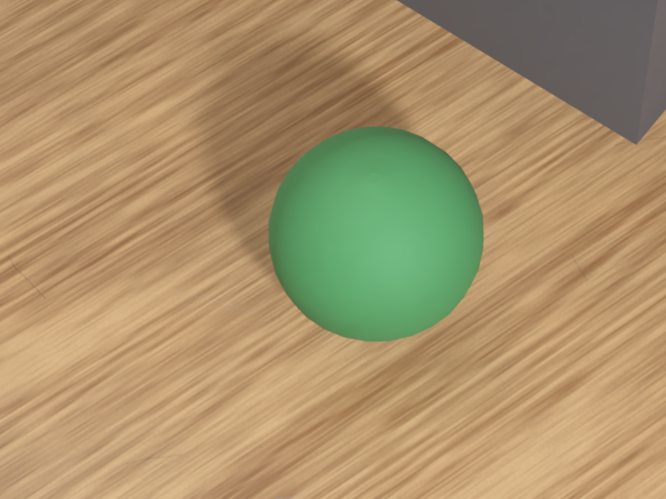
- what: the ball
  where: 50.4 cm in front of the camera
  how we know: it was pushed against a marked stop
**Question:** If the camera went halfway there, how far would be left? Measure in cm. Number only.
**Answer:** 25.2

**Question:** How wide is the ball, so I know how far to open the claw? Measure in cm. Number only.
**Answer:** 5.3

